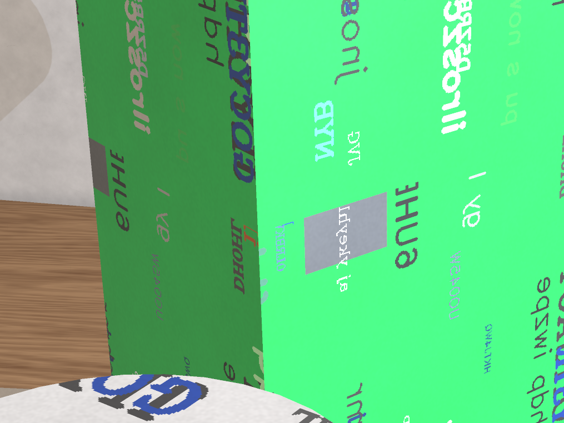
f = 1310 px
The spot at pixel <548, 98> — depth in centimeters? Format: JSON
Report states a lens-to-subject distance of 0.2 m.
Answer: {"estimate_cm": 20}
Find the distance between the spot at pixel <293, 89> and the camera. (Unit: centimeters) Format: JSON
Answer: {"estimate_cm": 17}
